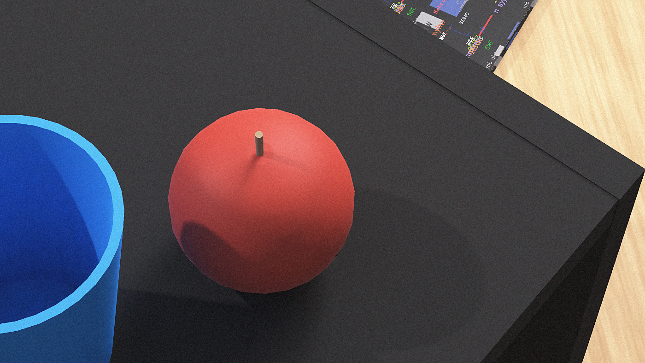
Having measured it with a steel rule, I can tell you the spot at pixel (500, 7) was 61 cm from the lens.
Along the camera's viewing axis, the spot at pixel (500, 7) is 61 cm out.
